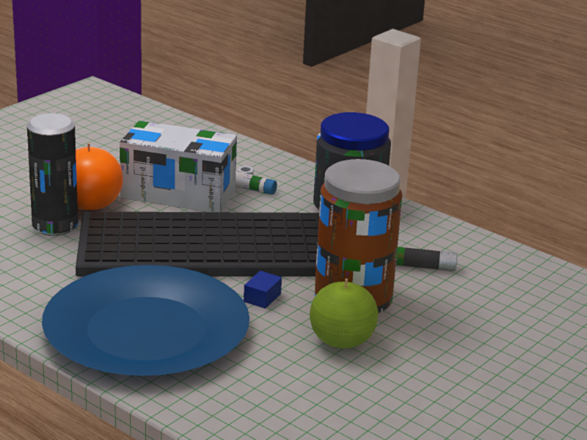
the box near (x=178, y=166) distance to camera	5 feet.
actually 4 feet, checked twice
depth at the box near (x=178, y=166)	4 feet.
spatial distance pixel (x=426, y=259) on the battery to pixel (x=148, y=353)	1 foot.
